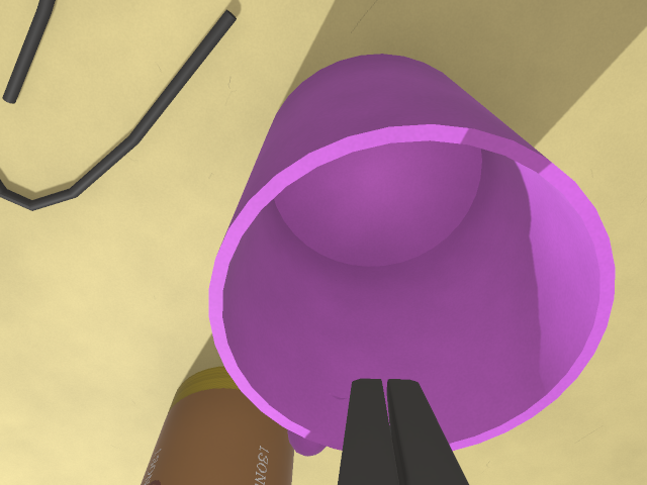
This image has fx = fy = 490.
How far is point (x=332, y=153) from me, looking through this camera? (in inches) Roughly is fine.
4 inches
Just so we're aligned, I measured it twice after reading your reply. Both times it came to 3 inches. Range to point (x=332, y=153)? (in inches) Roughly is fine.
3 inches
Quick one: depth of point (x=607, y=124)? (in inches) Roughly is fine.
6 inches
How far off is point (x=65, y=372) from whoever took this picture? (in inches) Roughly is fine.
8 inches
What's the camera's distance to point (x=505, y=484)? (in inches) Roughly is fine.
9 inches
